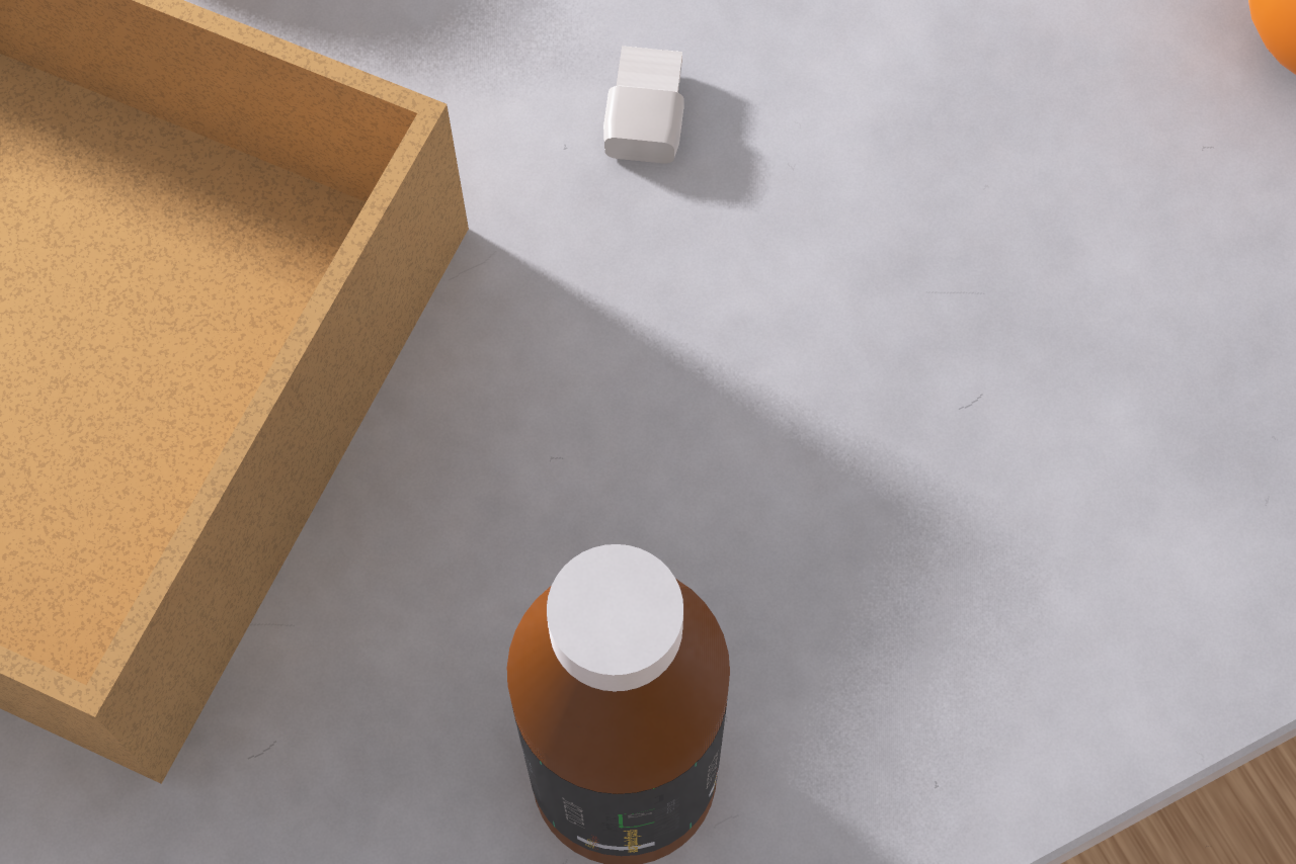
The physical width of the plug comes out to 1 in.
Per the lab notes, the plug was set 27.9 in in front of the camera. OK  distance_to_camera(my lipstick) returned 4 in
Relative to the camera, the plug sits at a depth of 27.9 in.
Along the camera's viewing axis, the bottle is 19.4 in out.
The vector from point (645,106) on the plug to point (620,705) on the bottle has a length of 11.1 in.
